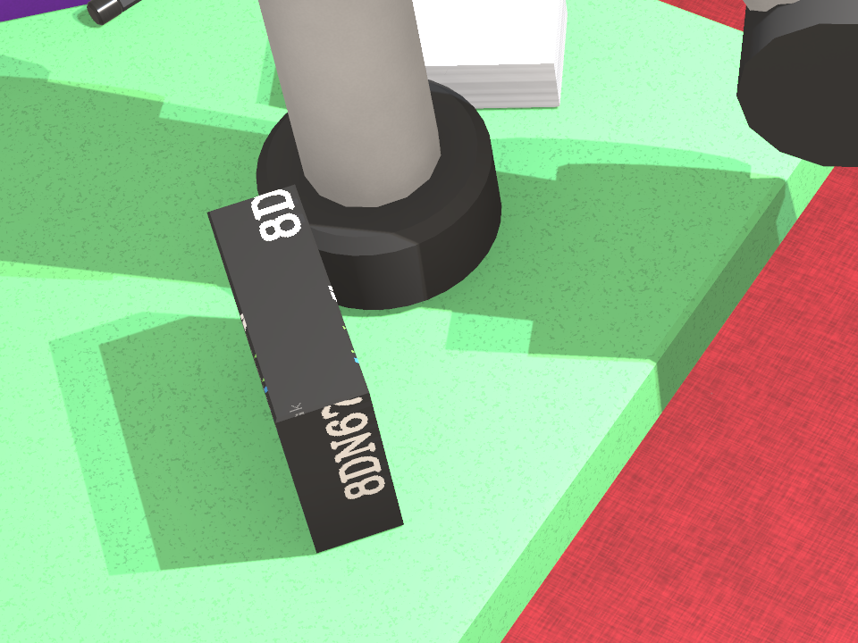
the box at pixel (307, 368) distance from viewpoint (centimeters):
68
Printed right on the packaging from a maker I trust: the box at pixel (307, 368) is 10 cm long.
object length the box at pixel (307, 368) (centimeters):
10
